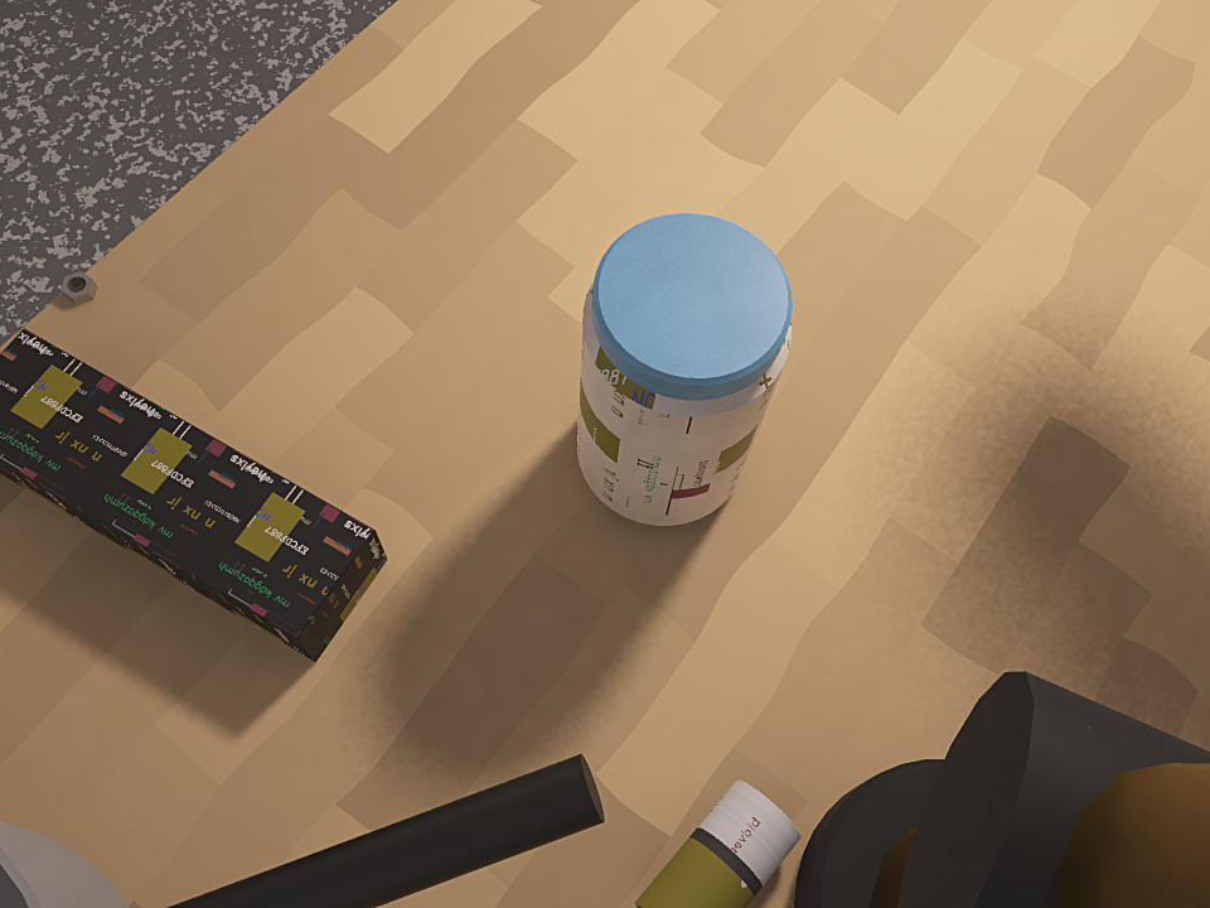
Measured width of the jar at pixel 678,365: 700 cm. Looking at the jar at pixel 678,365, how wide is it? About 7 cm, going by the photo. Is 700 cm a typo?
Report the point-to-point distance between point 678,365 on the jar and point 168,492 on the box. The distance is about 22 cm.
